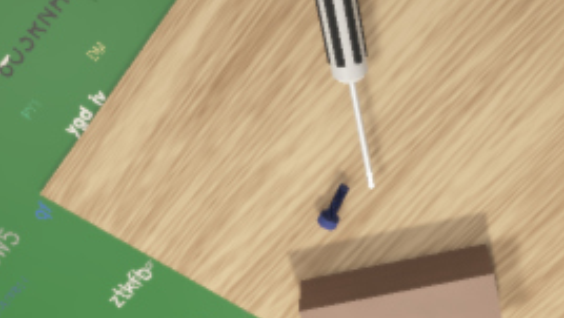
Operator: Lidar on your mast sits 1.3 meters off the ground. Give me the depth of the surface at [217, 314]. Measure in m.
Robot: 0.491 meters
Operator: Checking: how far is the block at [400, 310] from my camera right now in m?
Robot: 0.444 meters
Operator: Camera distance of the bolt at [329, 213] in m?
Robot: 0.439 meters
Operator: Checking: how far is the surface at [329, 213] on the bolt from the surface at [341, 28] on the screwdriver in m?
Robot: 0.109 meters
